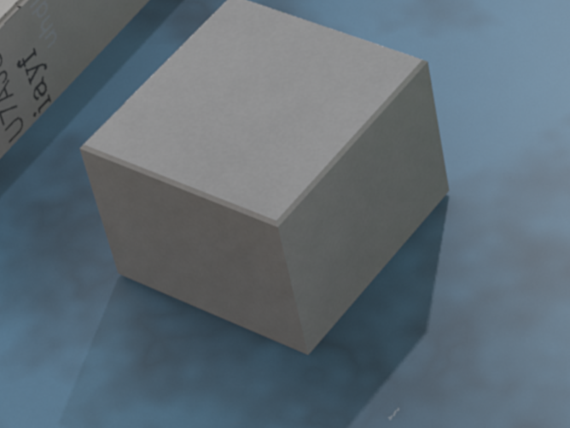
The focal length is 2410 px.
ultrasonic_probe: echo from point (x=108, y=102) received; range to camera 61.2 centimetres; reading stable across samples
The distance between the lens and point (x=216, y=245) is 53 centimetres.
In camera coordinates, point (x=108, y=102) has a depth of 61.2 centimetres.
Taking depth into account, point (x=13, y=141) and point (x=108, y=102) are 2.6 centimetres apart.
